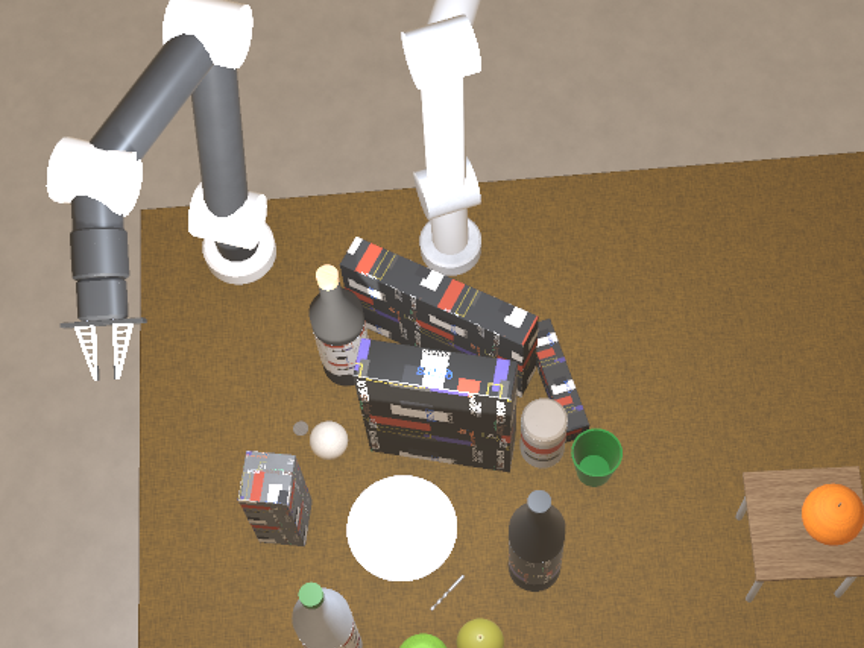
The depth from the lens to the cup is 2.22 m.
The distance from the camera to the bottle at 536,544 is 1.95 m.
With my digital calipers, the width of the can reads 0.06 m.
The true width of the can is 0.06 m.
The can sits 2.03 m from the camera.
